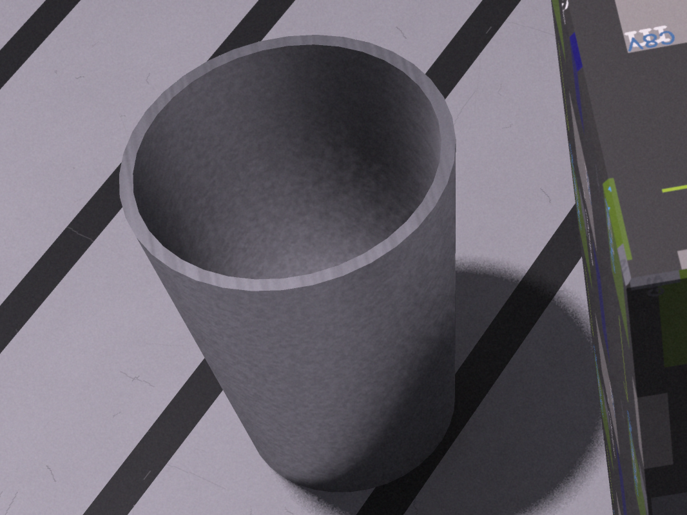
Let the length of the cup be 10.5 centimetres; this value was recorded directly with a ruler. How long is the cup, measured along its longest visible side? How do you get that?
Physical size ≈ 10.5 cm, as given
There's nothing to calculate: the length is 10.5 cm.
